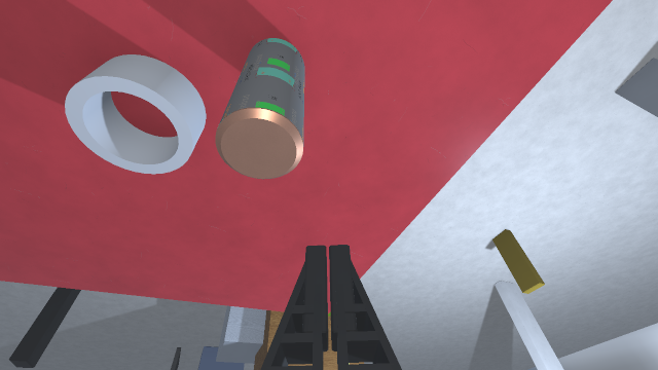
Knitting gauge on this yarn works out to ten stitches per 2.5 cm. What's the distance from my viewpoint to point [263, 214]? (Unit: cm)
Close to 41.3 cm.
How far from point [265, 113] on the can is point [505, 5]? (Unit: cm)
Looks like 23.6 cm.
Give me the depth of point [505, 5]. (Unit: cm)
It's 24.6 cm away.
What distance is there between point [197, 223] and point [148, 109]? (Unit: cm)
That's roughly 18.4 cm.
